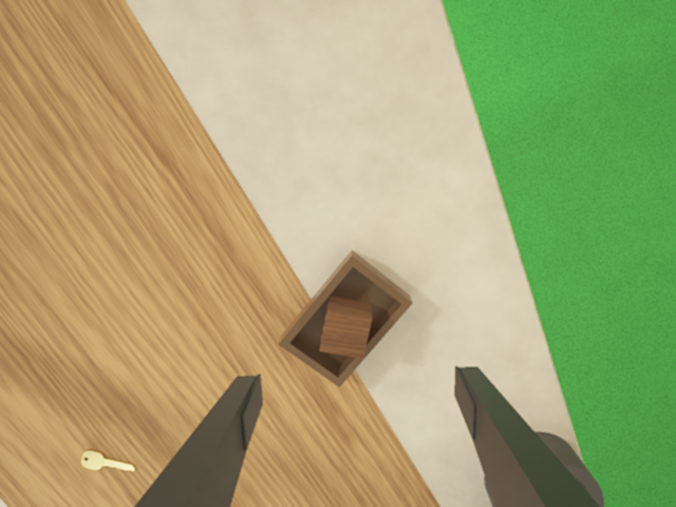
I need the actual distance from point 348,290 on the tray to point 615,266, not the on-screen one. around 117.3 cm
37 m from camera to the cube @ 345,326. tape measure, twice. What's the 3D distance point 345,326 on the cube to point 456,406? around 14.9 cm
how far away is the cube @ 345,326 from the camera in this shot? About 36.8 cm, going by the photo. Is 37 m a typo?
